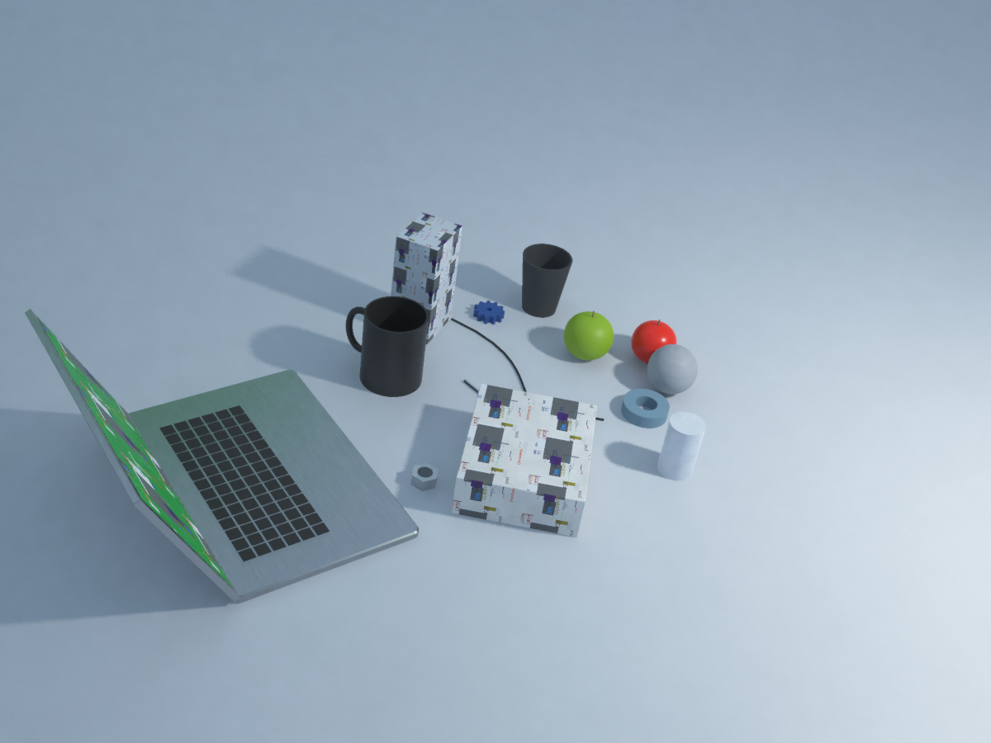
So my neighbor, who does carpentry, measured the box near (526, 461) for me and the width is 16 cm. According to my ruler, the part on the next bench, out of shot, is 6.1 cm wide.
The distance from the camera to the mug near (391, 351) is 162 cm.
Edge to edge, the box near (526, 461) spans 16 cm.
